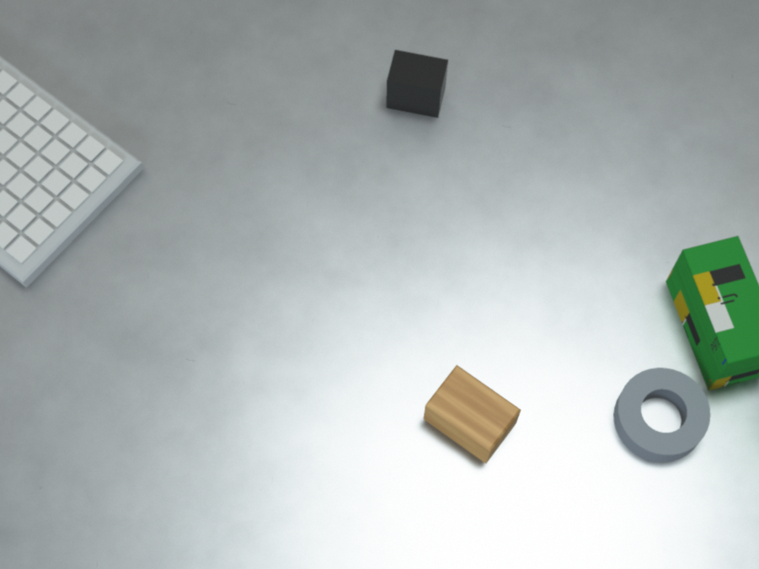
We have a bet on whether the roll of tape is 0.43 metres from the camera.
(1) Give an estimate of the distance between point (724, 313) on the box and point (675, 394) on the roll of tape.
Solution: ~0.067 metres.
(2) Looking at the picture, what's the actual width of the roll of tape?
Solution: ~0.064 metres.
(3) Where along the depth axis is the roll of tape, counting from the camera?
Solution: ~0.91 metres.
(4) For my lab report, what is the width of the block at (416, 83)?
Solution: ~0.044 metres.
